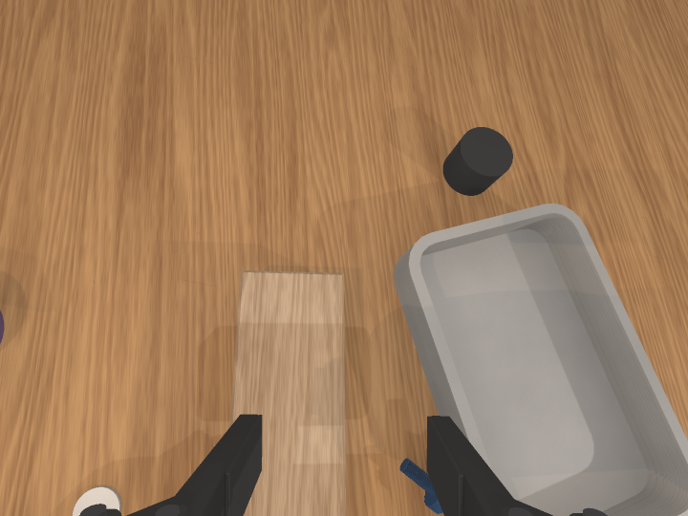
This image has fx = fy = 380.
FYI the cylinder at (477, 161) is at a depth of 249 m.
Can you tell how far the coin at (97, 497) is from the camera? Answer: 190 mm
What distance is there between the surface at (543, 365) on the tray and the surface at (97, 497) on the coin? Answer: 262 mm
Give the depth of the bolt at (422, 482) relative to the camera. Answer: 205 mm
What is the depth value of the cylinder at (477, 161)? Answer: About 249 mm, going by the photo. Is 249 m a typo?
